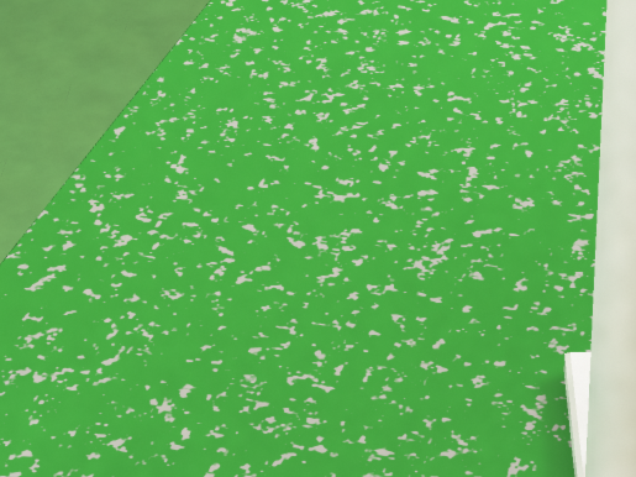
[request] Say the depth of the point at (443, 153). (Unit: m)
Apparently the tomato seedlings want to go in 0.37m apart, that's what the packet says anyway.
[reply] 1.016
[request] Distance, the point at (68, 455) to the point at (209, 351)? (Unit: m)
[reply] 0.081
